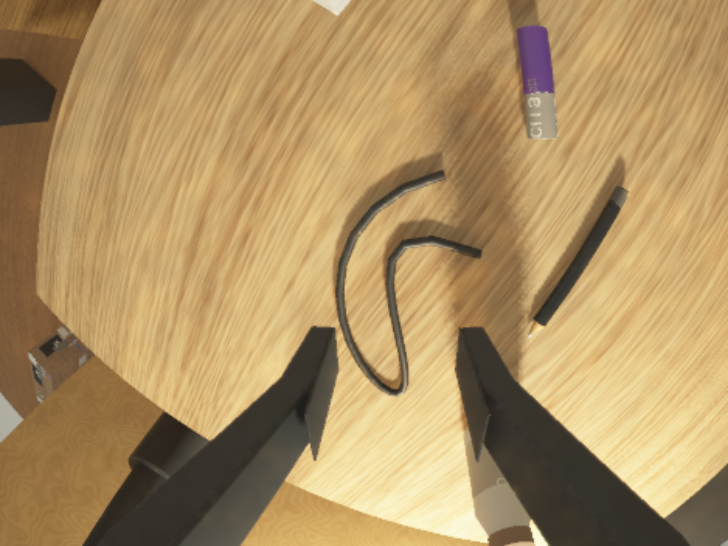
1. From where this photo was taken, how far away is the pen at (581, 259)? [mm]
188 mm.
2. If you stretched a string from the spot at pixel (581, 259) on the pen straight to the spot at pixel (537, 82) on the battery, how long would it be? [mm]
112 mm.
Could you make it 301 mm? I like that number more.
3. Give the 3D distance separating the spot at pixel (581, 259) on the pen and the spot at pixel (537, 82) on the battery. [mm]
112 mm.
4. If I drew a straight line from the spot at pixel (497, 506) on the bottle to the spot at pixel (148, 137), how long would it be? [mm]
346 mm.
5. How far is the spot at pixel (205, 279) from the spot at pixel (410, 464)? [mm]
238 mm.
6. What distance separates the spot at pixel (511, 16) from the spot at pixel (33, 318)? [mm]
2905 mm.
